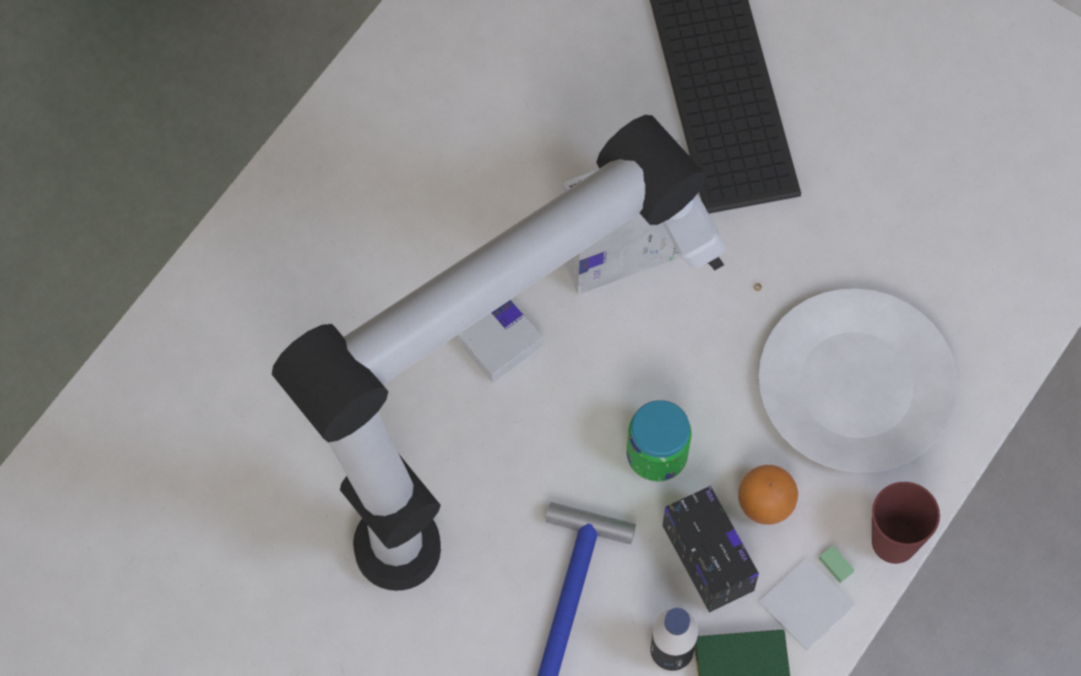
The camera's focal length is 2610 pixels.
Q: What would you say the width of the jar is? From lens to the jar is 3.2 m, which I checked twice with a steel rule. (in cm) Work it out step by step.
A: Distance = 320.0 cm (given)
Endpoints: (627, 435), (689, 446)
Apparent size = sqrt((689 - 627)^2 + (446 - 435)^2) = 63 px
True size = distance * apparent size / focal length = 320.0 * 63 / 2610 = 7.7 cm
